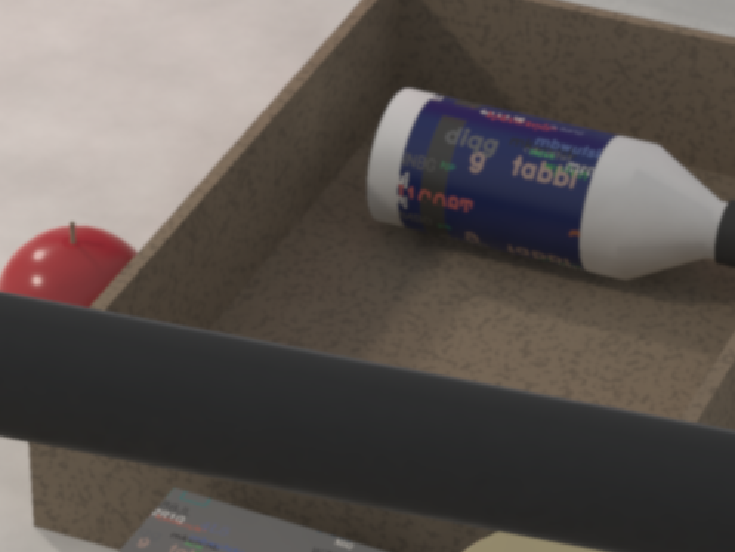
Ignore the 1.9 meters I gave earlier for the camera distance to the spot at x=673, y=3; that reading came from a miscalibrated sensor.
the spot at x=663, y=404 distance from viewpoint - 1.619 meters
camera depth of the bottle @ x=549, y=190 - 1.671 meters
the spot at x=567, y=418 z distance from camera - 1.135 meters
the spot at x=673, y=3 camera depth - 1.917 meters
